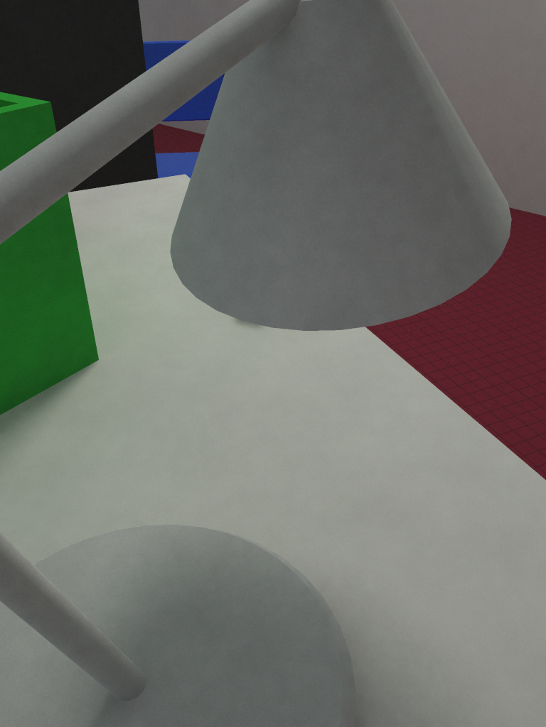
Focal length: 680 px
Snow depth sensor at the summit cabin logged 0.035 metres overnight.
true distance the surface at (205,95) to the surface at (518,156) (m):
1.568
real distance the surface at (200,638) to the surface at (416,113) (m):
0.208
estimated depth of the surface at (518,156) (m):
3.206
